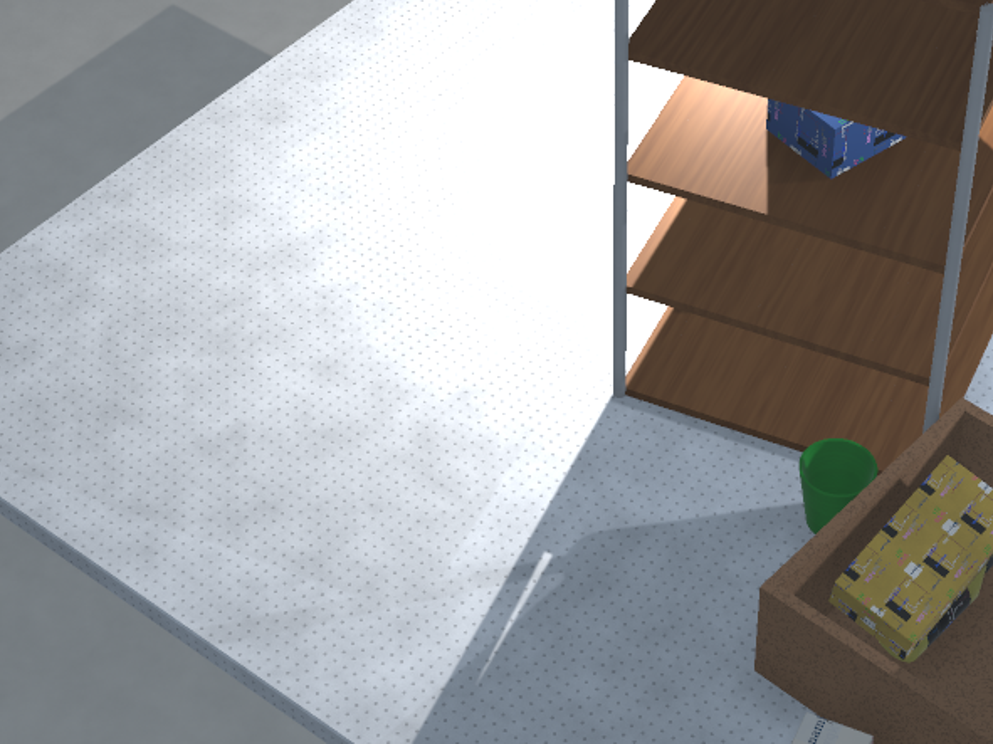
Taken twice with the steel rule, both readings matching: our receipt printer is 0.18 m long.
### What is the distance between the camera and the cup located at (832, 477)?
2.25 m

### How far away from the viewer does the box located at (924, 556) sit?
2.09 m

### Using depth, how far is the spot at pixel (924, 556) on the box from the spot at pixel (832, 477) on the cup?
0.18 m

